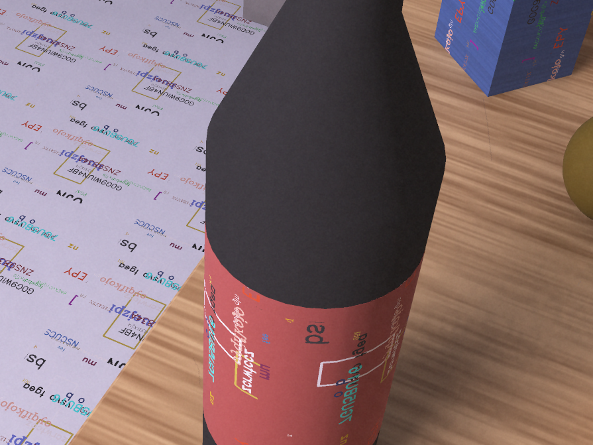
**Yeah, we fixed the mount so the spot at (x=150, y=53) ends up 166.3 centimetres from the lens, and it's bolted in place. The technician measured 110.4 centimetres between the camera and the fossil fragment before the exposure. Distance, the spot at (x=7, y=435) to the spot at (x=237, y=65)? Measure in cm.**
The vector from the spot at (x=7, y=435) to the spot at (x=237, y=65) has a length of 74.6 centimetres.

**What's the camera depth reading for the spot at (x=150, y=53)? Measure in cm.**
The depth of the spot at (x=150, y=53) is 166.3 centimetres.

